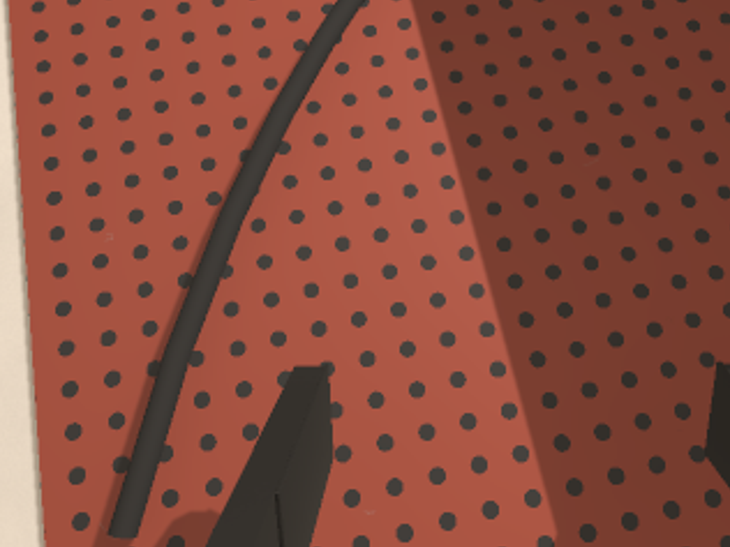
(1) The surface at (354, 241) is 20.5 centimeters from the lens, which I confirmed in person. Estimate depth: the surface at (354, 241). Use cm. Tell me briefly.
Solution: The distance between the lens and the surface at (354, 241) is 20.5 centimeters.
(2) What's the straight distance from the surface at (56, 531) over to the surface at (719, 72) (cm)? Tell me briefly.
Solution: The 3D distance between the surface at (56, 531) and the surface at (719, 72) comes to 26.6 centimeters.
